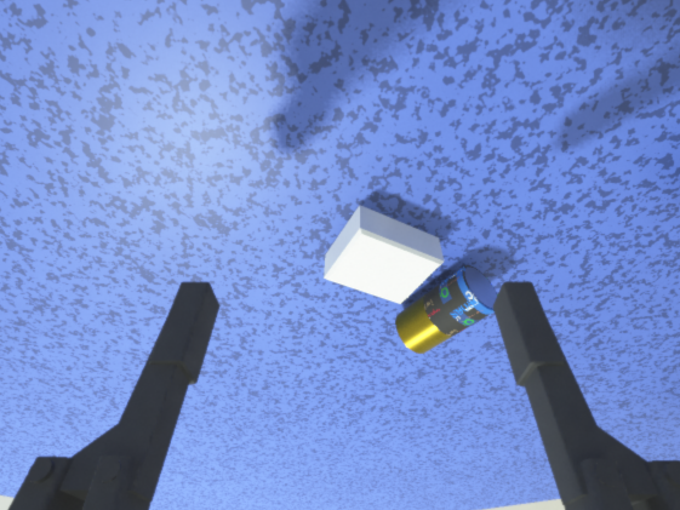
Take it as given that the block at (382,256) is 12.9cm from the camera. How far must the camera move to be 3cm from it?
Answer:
9.9cm.
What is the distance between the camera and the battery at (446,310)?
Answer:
~14.6cm.
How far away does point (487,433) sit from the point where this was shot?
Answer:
~28.2cm.
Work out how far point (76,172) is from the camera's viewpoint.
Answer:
~12.5cm.
